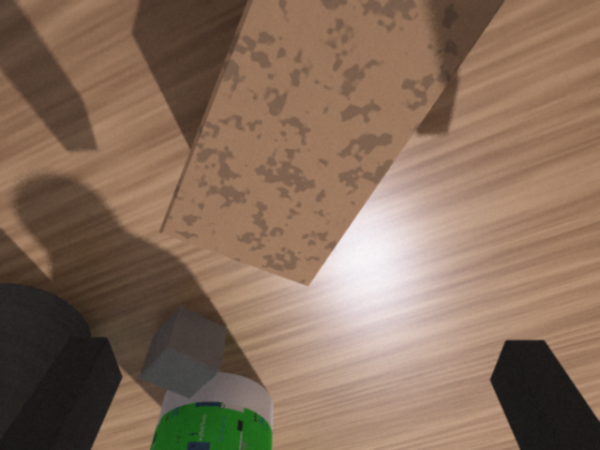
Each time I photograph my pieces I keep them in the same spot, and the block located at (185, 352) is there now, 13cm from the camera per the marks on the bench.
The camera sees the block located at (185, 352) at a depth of 13cm.
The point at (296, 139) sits 7.1cm from the camera.
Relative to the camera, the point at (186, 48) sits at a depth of 9.6cm.
